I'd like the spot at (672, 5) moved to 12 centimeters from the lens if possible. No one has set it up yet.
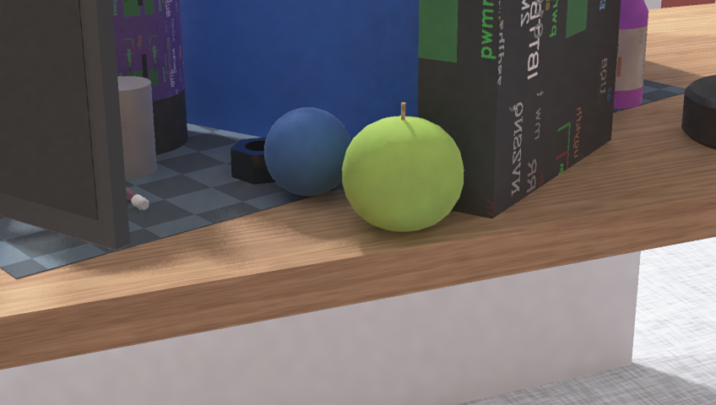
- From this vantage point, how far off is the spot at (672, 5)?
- The spot at (672, 5) sits about 356.6 centimeters away.
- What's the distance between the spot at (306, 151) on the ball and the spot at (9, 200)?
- Just about 25.4 centimeters.
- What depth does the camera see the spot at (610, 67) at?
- I'd estimate 85 centimeters.
